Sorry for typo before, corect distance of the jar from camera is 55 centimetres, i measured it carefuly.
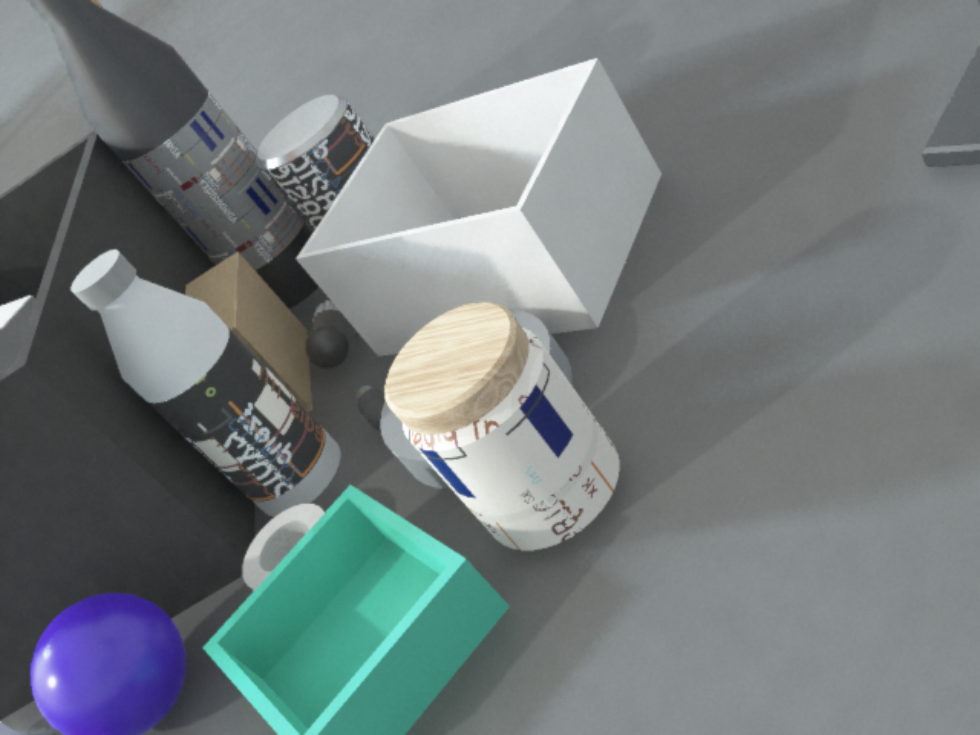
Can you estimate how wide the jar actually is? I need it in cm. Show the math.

Depth: about 55.0 cm (your figure)
Edges: (444, 478), (564, 376)
Size in the image = sqrt((564 - 444)^2 + (478 - 376)^2) = 157 px
Focal length: about 1080 px
Real size = depth * size in the image / focal length = 55.0 * 157 / 1080 = 8.0 cm
